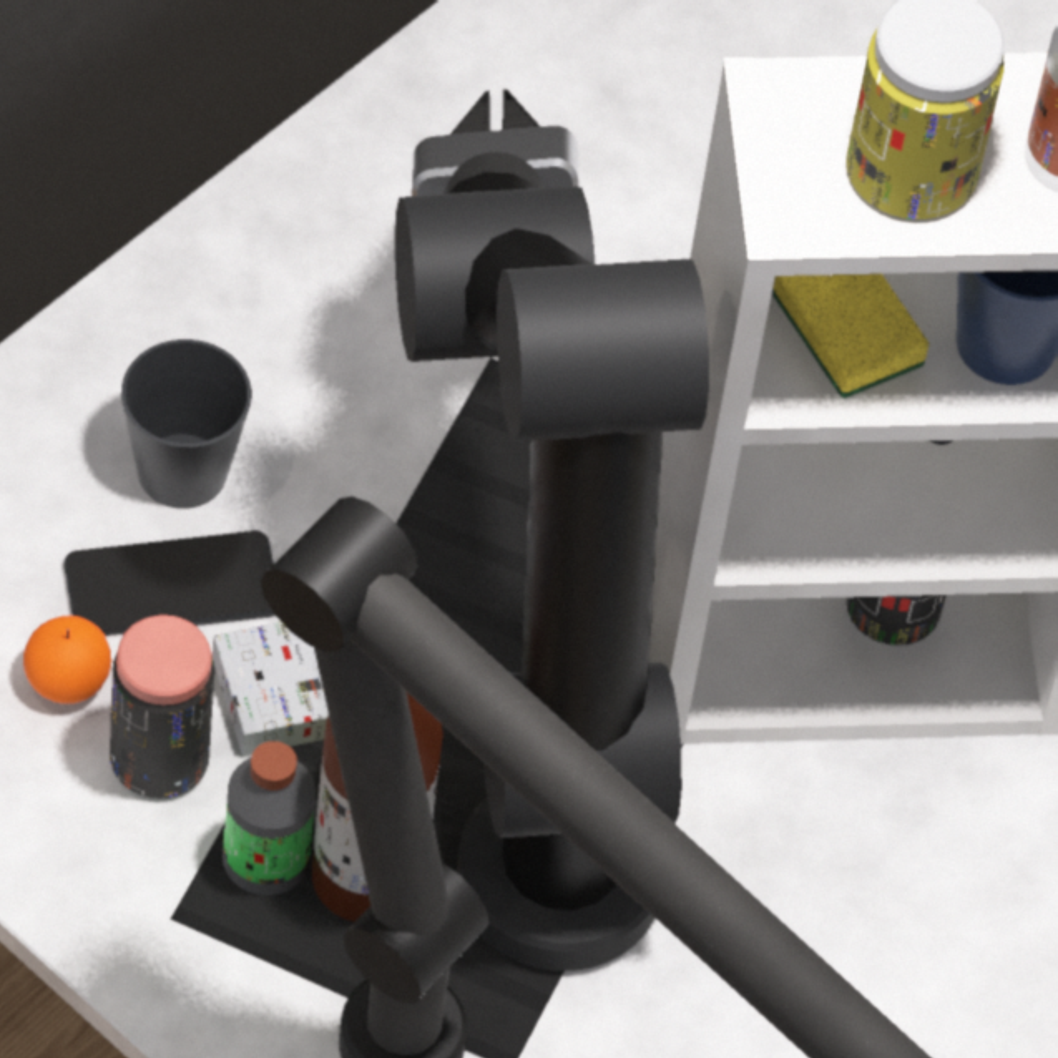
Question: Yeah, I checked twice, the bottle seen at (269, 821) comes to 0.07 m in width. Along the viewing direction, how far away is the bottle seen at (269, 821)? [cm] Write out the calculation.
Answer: Real span ≈ 7.0 cm (as stated)
Edge pixels: (227, 814), (311, 821)
Span in pixels = √((311 - 227)² + (821 - 814)²) = 84 px
Focal length ≈ 5760 px
Depth = focal length × real span / span in pixels = 5760 × 7.0 / 84 = 480.0 cm
